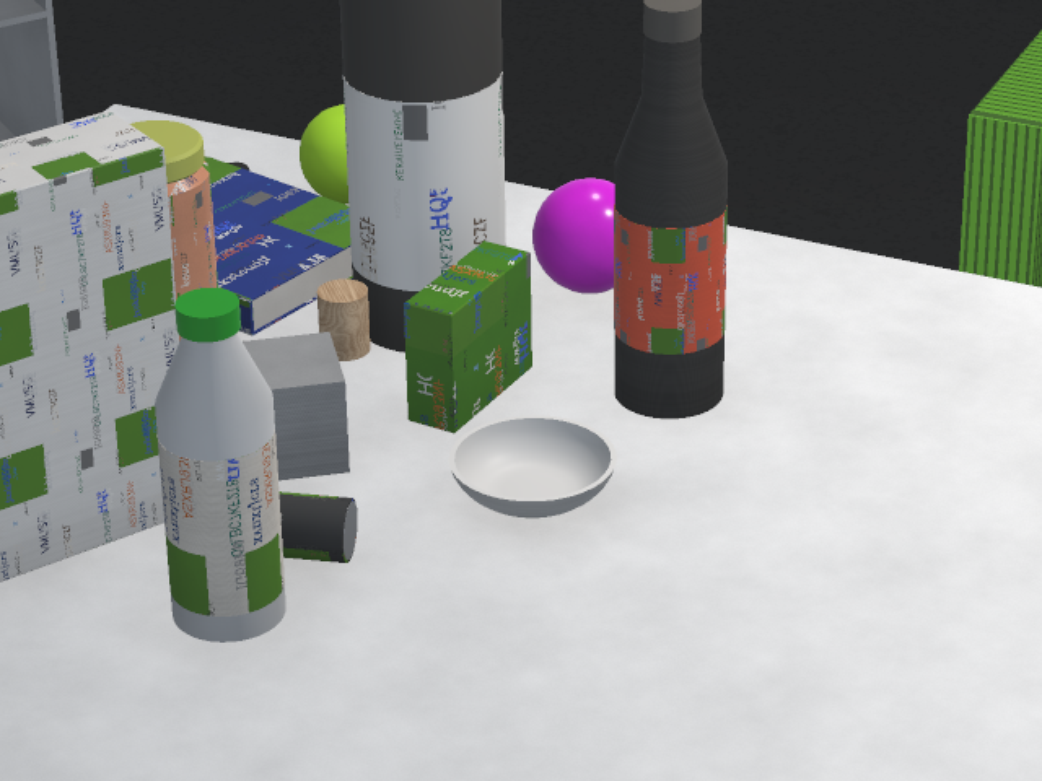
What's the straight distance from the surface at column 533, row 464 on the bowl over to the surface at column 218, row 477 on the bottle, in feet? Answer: ~0.8 feet
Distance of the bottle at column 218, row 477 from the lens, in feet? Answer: ~4.8 feet
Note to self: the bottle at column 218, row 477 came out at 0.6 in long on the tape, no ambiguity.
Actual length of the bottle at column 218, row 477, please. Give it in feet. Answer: 0.6 in can't be right. It looks like about 0.6 feet.
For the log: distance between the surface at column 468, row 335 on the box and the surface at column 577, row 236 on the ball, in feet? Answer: ~0.5 feet
